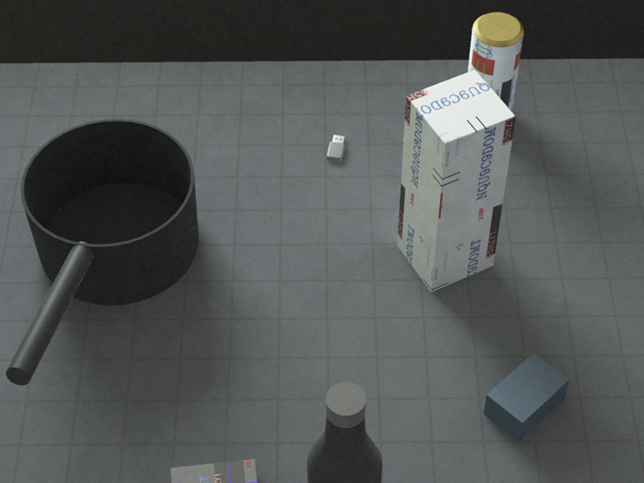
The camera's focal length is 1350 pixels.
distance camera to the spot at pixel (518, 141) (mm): 1492
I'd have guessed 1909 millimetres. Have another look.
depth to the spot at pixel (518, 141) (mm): 1492
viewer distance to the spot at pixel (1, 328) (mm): 1331
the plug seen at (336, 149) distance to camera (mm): 1475
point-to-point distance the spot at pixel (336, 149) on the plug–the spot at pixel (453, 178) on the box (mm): 264
